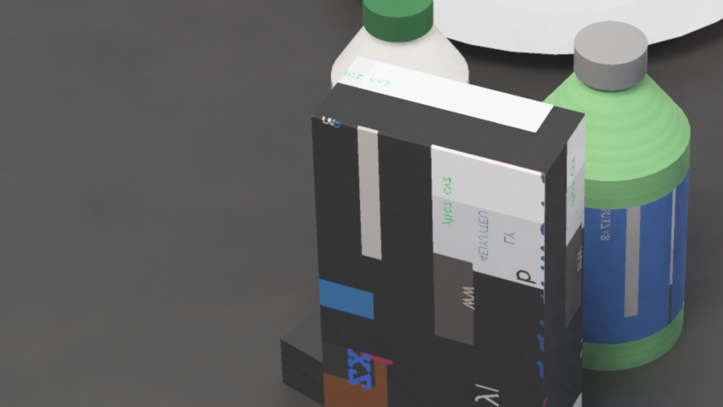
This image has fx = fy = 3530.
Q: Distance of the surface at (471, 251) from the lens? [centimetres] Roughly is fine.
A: About 136 centimeters
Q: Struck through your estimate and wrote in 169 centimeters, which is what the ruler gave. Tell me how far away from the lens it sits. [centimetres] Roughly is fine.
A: 169 centimeters
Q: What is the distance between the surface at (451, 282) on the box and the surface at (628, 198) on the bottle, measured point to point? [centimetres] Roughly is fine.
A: About 13 centimeters
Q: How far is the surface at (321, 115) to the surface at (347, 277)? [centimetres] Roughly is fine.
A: About 10 centimeters
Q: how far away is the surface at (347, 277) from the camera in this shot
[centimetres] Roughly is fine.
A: About 174 centimeters
